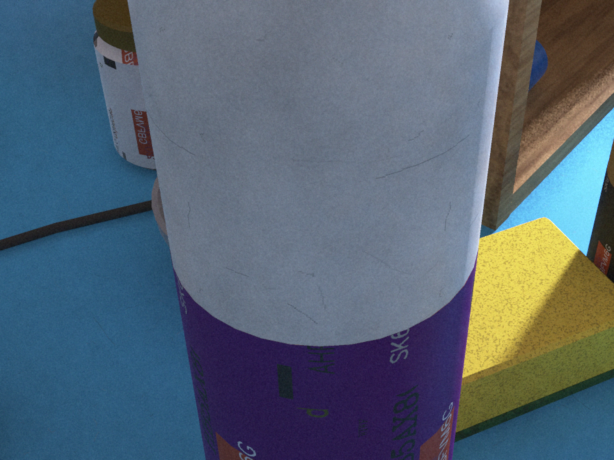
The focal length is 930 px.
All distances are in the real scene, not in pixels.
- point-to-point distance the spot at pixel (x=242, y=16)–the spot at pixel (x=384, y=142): 3.9 centimetres
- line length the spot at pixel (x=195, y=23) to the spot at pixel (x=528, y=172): 35.5 centimetres
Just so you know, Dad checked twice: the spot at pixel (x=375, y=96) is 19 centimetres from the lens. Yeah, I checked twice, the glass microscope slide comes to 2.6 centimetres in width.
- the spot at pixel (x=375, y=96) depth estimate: 19 centimetres
